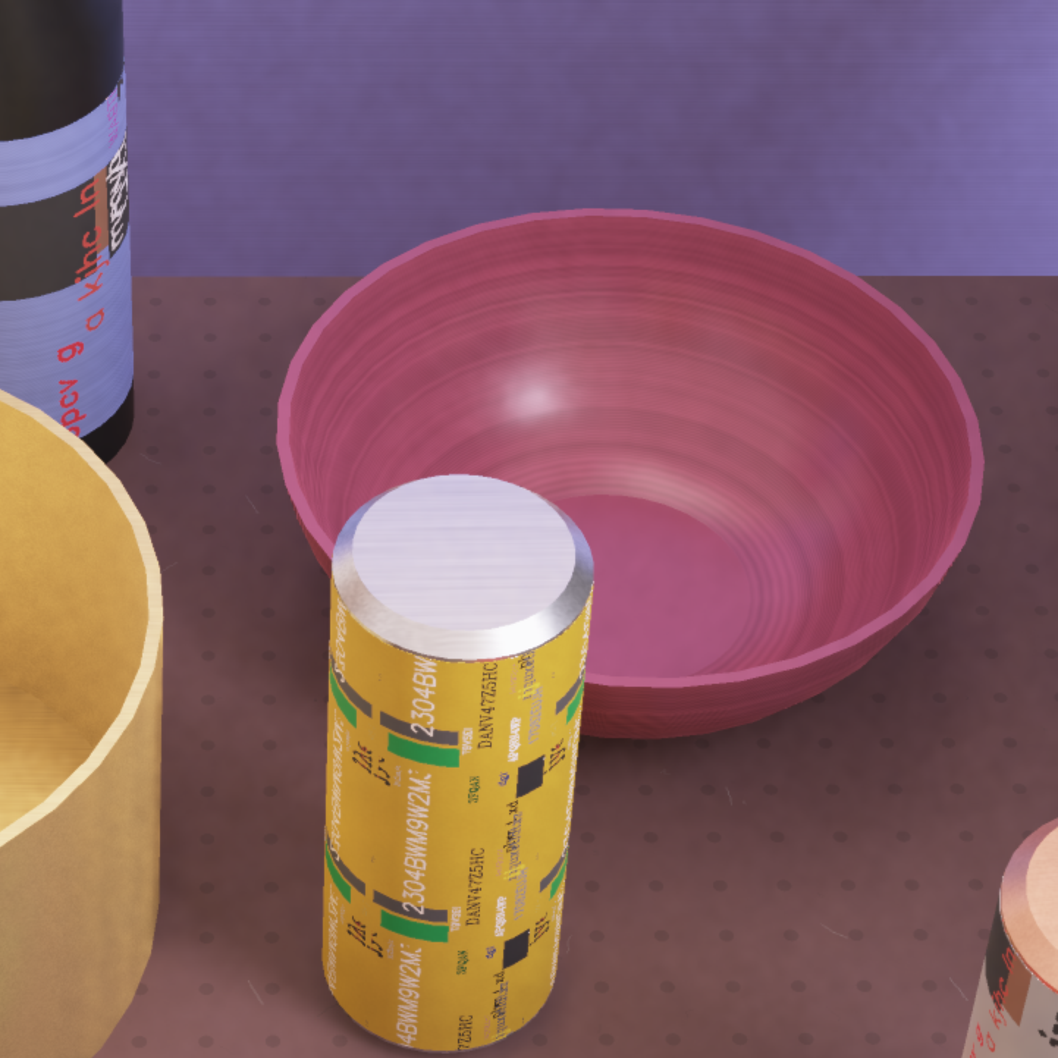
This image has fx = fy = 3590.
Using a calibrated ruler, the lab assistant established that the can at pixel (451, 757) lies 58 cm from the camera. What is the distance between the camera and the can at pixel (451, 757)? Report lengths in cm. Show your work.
Distance ≈ 58.0 cm, as given
No estimate is needed, so the answer is 58.0 cm.
